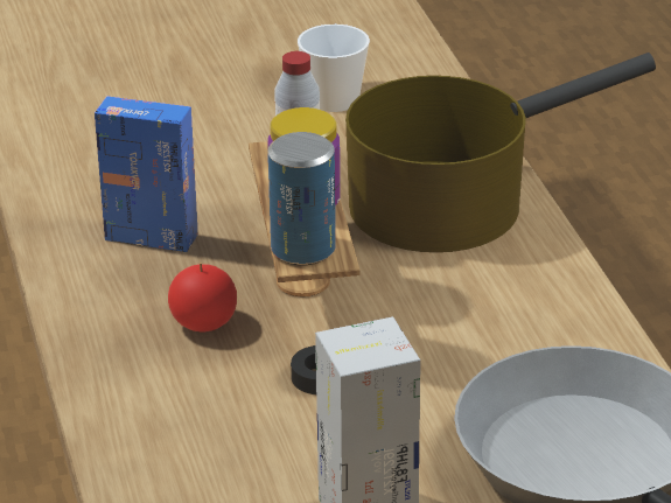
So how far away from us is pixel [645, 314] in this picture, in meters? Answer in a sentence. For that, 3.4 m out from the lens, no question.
The distance from the camera to pixel [645, 314] is 3.4 m.
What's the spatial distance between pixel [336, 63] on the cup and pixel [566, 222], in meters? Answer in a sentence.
The vector from pixel [336, 63] on the cup to pixel [566, 222] has a length of 0.33 m.
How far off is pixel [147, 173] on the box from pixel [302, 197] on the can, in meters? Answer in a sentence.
Measured point to point, pixel [302, 197] on the can and pixel [147, 173] on the box are 0.25 m apart.
